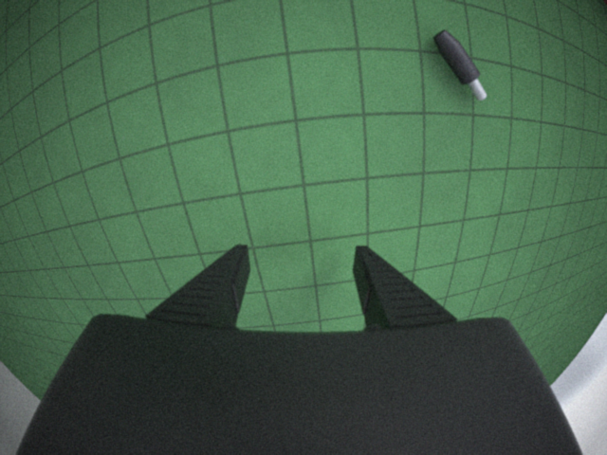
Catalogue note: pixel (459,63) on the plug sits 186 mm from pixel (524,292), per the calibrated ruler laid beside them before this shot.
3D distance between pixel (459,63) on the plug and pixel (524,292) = 186 mm
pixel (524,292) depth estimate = 159 mm
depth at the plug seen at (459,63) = 80 mm
